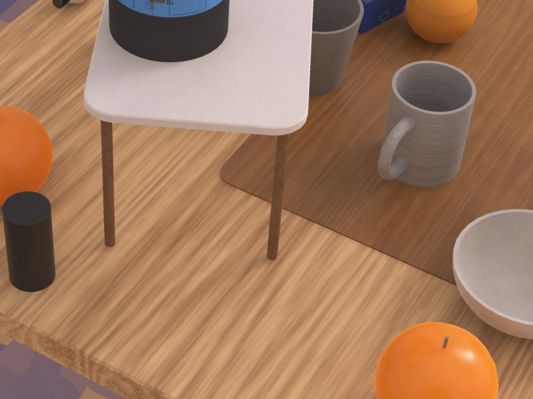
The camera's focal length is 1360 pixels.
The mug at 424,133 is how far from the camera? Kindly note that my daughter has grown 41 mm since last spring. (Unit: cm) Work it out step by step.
True size ~ 10.3 cm
Edge pixels: (416, 186), (438, 61)
Size in the image = sqrt((438 - 416)**2 + (186 - 61)**2) = 127 px
Distance = focal length * true size / size in the image = 1360 * 10.3 / 127 = 110.3 cm
